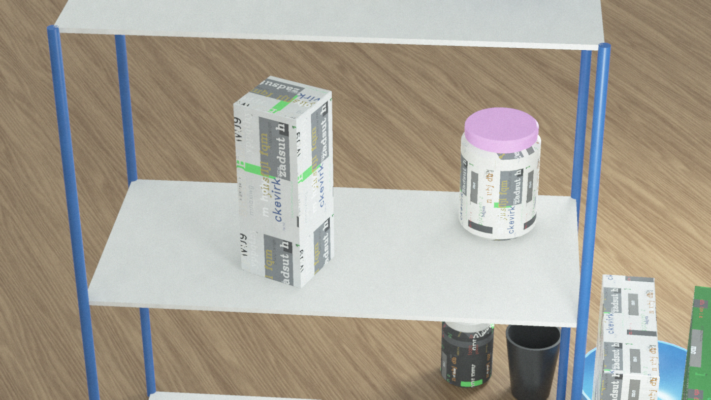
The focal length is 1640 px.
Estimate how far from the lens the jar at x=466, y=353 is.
The camera depth at the jar at x=466, y=353 is 6.6 feet.
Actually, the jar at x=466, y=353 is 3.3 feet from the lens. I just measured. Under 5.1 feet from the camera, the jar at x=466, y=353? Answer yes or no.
yes
